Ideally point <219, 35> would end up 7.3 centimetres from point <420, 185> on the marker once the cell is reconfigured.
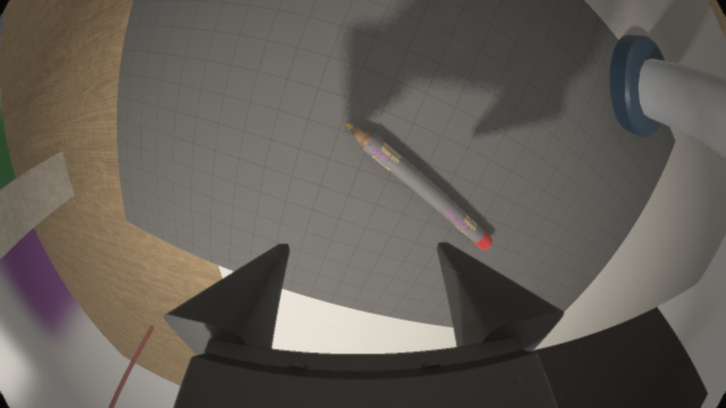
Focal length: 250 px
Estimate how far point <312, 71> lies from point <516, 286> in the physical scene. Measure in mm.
144 millimeters
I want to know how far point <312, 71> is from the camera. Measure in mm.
131 millimeters
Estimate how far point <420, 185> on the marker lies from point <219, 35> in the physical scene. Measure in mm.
160 millimeters
